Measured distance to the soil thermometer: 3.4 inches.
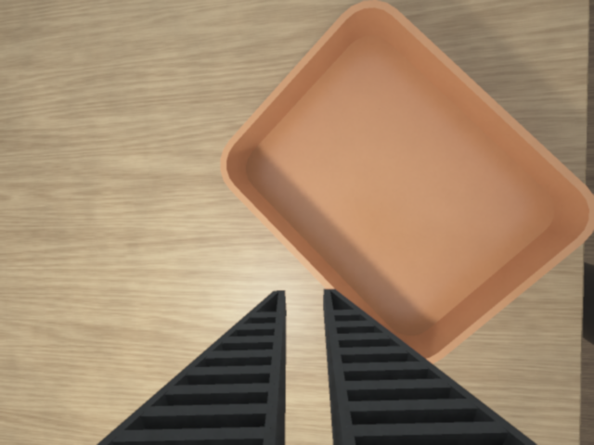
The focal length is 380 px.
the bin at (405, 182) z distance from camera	15.5 inches
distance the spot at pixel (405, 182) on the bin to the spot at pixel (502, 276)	5.1 inches
